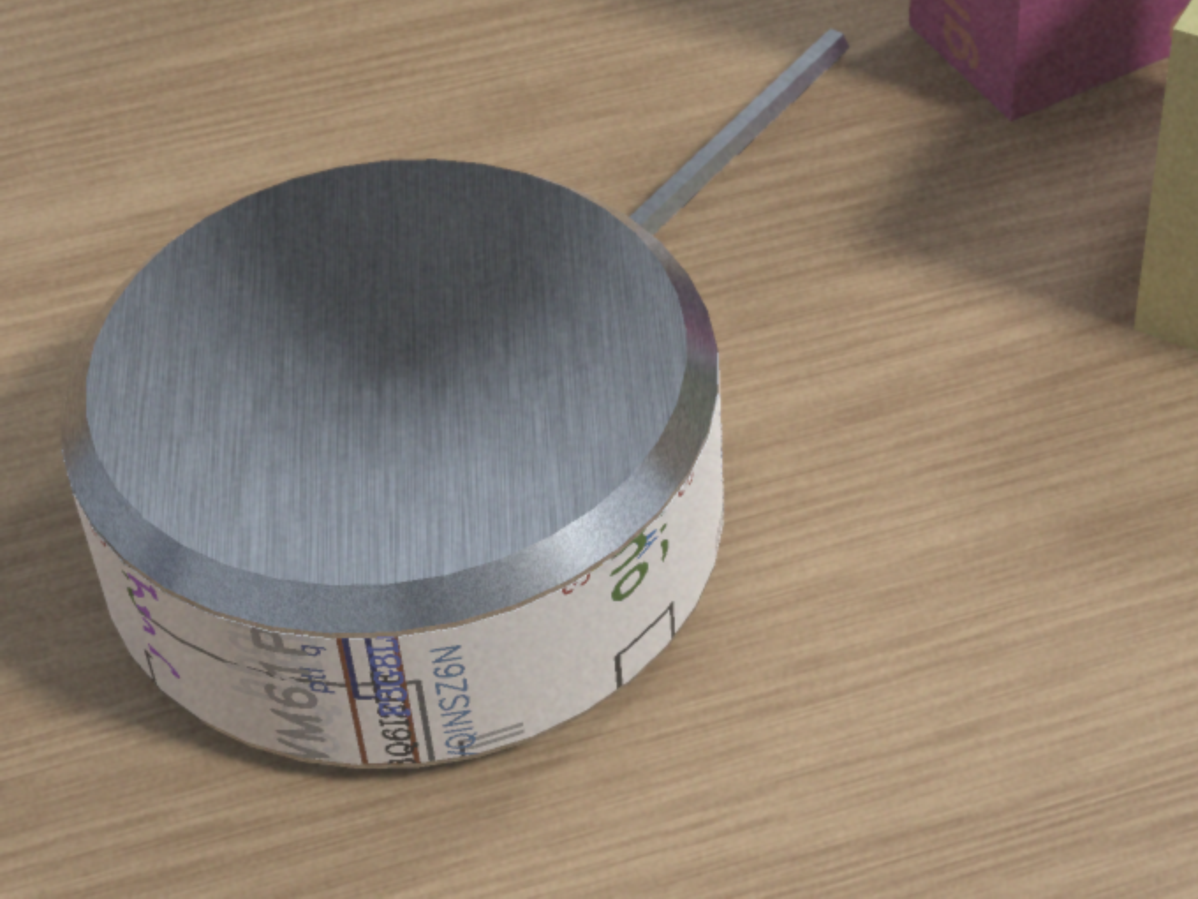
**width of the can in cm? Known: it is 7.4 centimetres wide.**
7.4 centimetres

